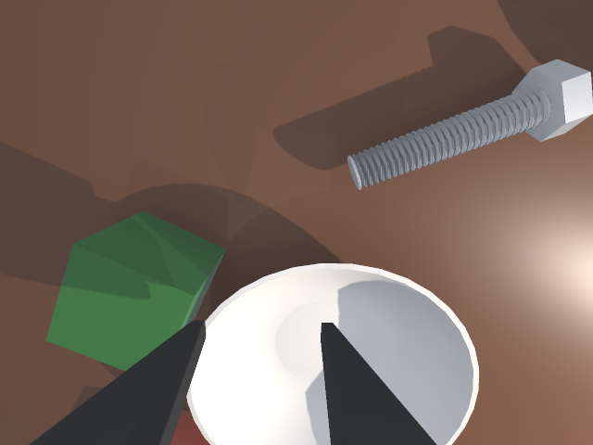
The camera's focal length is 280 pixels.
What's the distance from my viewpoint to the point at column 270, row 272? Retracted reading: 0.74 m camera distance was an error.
0.19 m
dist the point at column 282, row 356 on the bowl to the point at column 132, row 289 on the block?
0.12 m
